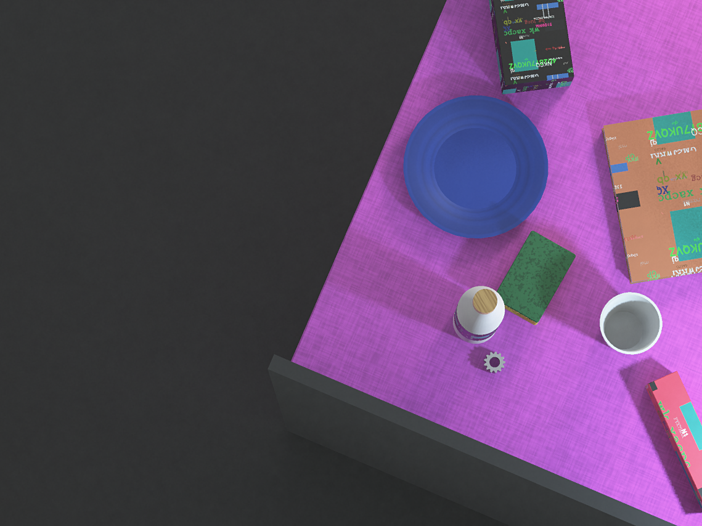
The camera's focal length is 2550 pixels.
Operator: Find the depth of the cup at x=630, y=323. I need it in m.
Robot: 3.36 m.
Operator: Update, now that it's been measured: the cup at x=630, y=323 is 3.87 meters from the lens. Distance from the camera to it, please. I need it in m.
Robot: 3.87 m.
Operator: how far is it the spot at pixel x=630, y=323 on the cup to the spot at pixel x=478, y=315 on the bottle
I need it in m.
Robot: 0.33 m.
